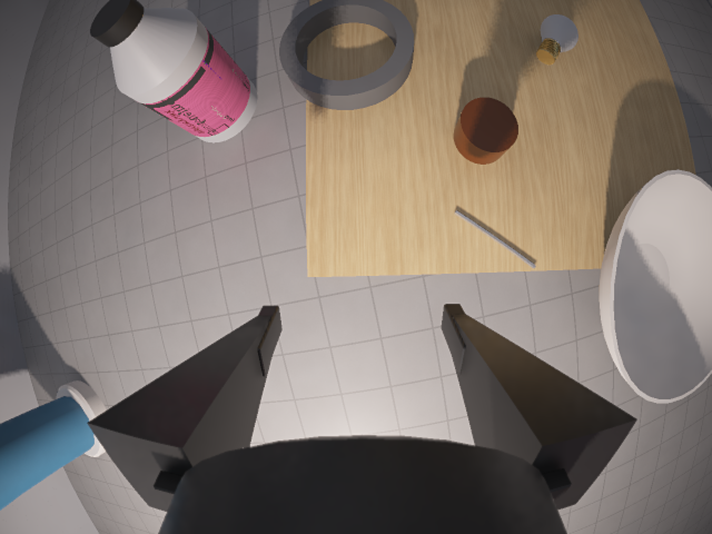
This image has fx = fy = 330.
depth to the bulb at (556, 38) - 184mm
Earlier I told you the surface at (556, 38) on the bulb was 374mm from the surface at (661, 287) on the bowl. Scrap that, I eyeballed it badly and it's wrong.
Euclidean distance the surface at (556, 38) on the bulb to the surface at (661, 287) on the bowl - 223mm
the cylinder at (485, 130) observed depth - 192mm
